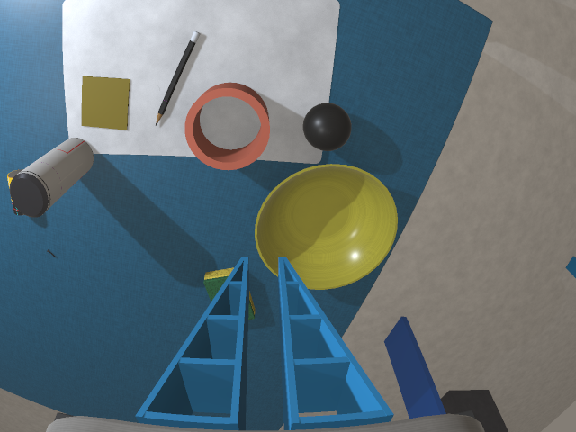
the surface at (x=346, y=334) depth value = 1.81 m.
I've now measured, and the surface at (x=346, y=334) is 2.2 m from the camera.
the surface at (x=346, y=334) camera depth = 2.2 m.
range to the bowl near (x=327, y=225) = 0.607 m.
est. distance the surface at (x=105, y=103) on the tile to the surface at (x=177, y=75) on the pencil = 0.125 m.
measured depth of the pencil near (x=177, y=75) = 0.466 m.
